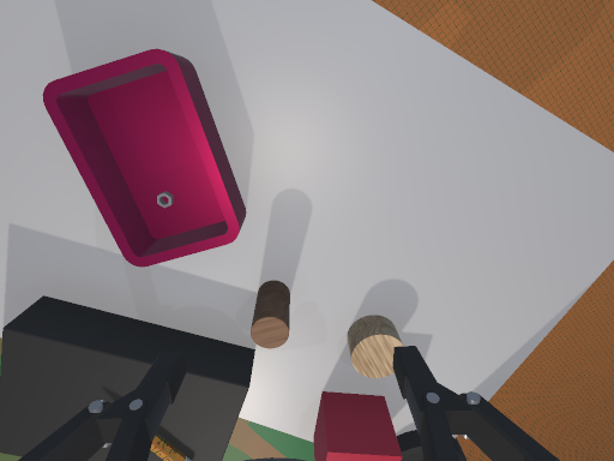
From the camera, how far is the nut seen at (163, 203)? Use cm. 24.6 cm
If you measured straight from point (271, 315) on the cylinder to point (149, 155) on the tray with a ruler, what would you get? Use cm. 13.6 cm
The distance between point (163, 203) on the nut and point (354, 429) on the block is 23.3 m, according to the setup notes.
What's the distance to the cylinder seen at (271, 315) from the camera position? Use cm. 23.3 cm
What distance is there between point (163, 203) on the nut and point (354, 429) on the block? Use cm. That 23.3 m doesn't fit this picture. I'd estimate 23.3 cm.
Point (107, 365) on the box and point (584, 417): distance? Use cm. 169.8 cm
